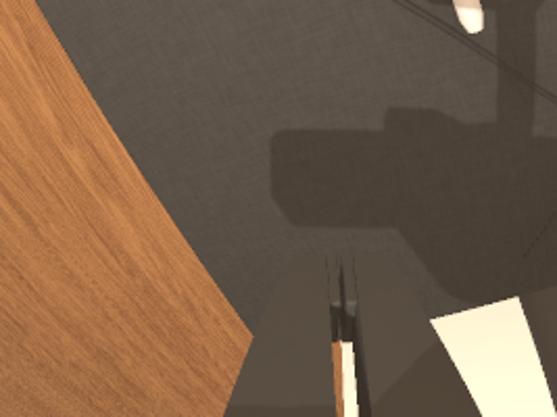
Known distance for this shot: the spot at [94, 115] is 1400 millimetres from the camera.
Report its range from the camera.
Depth: 1400 millimetres.

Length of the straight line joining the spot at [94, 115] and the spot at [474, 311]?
I get 1146 millimetres.

